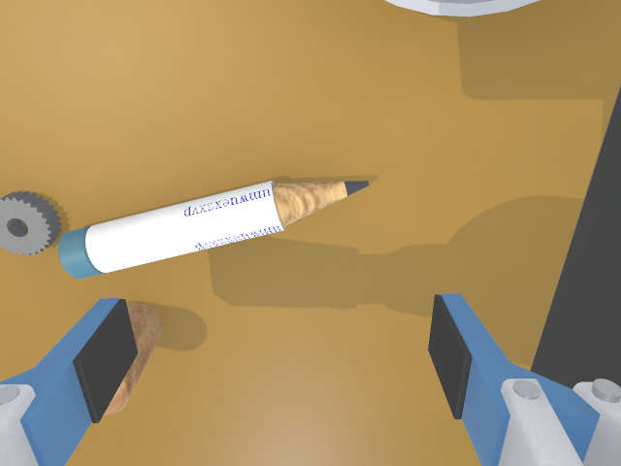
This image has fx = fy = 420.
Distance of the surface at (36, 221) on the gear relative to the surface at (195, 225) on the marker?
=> about 59 mm
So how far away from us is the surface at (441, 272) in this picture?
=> about 170 mm
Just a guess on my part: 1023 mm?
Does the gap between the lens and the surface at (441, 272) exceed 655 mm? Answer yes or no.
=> no
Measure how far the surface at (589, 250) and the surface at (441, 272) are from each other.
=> about 1021 mm
